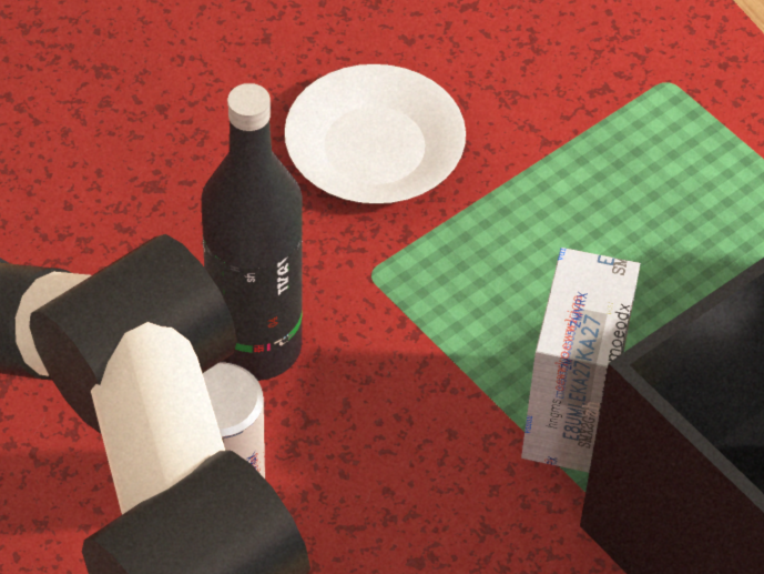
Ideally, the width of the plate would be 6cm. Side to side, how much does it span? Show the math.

Depth ≈ 210.8 cm
Edge pixels: (285, 133), (465, 133)
Size in the image = 465 - 285 = 180 px
Focal length ≈ 2470 px
Real size = depth * size in the image / focal length = 210.8 * 180 / 2470 = 15.4 cm
